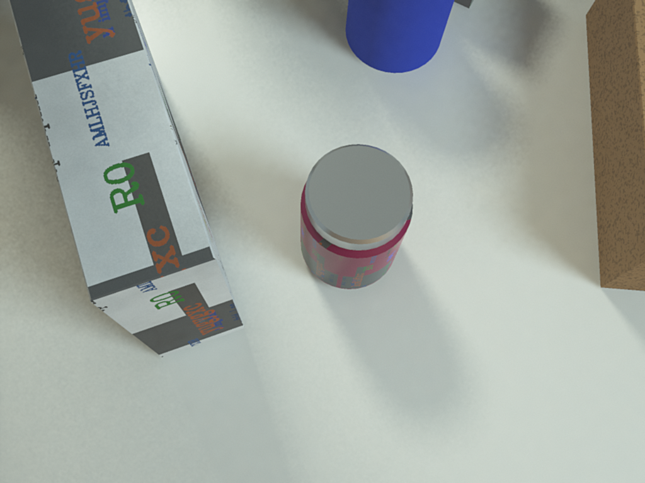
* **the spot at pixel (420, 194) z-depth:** 19.3 in
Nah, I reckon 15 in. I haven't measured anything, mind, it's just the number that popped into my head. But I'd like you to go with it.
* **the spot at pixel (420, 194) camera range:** 19.3 in
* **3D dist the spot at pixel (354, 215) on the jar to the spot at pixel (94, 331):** 7.8 in
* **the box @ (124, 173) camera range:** 12.4 in
